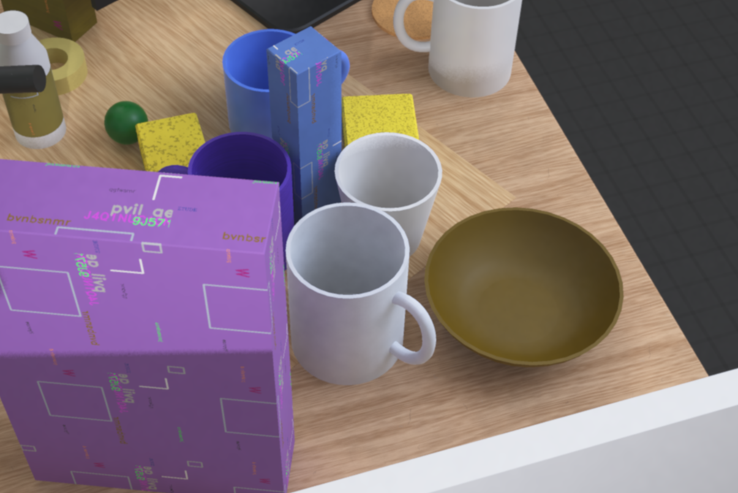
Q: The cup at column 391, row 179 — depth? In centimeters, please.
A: 100
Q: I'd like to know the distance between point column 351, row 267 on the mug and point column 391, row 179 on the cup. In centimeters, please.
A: 10
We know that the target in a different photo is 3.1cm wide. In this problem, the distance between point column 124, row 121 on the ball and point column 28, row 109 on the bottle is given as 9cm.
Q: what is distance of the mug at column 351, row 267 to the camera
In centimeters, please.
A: 100
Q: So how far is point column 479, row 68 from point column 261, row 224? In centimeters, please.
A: 55
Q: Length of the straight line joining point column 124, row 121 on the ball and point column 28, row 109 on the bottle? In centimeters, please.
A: 9
